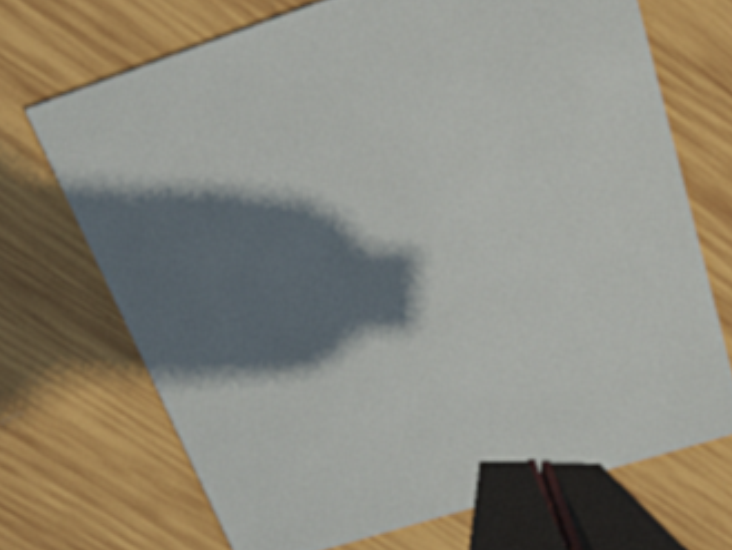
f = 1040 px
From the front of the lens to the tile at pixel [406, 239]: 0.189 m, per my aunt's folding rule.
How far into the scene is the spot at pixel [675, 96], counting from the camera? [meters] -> 0.182 m
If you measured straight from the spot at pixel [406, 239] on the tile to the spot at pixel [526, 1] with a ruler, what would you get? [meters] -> 0.047 m
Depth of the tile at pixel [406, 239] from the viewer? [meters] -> 0.189 m
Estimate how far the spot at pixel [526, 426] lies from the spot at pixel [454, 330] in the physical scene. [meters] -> 0.025 m
